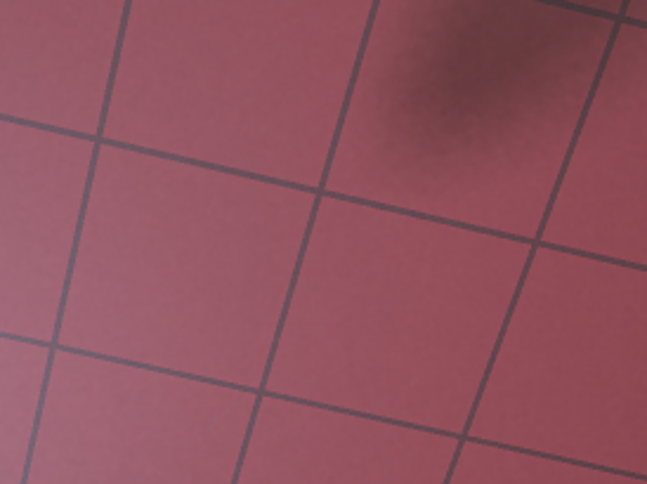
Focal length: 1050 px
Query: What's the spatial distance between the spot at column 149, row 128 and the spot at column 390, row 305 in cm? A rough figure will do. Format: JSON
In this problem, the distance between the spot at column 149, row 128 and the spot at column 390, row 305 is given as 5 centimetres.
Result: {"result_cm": 5}
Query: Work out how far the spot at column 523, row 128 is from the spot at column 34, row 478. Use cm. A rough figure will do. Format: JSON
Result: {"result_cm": 10}
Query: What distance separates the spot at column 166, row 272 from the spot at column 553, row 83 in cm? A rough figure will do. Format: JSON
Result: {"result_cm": 7}
